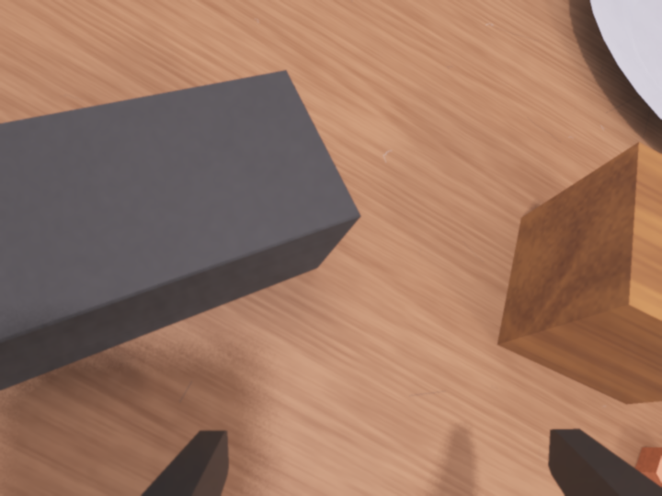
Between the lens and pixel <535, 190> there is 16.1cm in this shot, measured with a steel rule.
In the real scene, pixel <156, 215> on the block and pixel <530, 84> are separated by 15.1cm, point to point.
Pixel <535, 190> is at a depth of 16.1cm.
